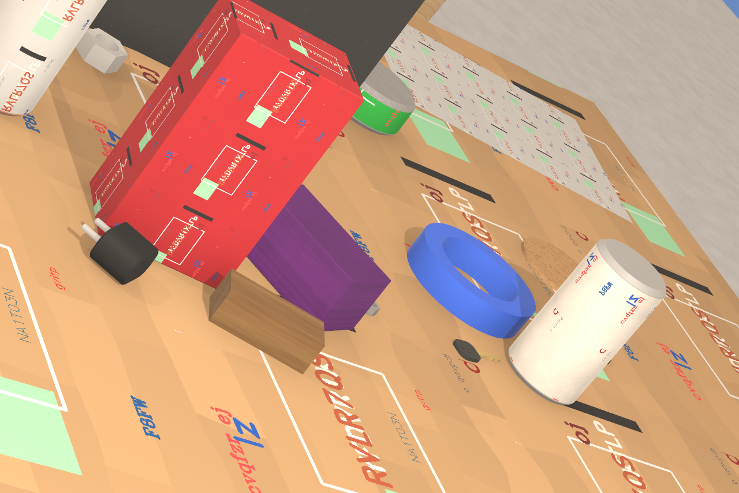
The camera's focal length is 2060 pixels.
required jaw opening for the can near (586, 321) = 0.2 feet
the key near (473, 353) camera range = 5.1 feet
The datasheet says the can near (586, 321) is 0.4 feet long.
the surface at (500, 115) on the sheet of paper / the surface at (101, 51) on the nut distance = 1.9 feet
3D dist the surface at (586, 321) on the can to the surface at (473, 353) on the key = 0.3 feet
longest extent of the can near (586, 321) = 0.4 feet
